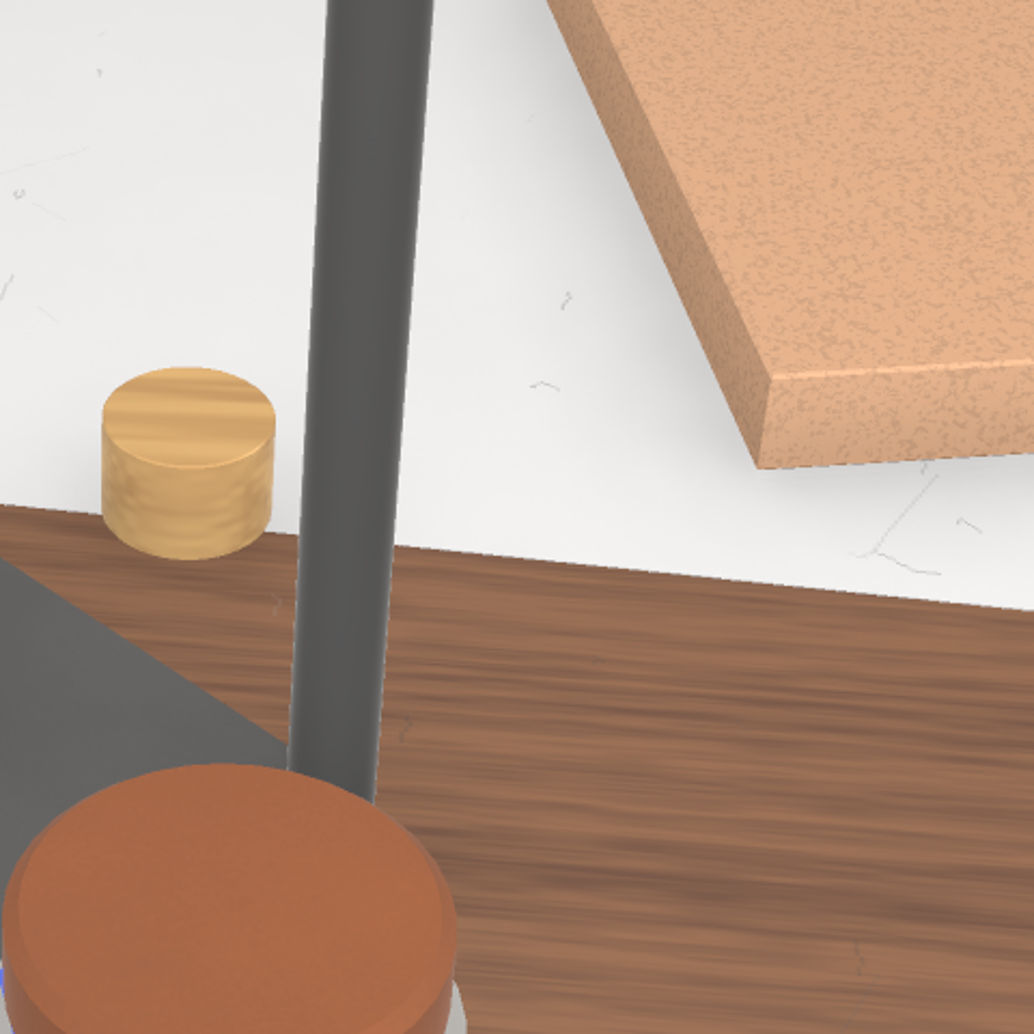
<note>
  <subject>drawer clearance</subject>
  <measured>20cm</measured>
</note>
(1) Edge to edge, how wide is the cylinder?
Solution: 3.3cm
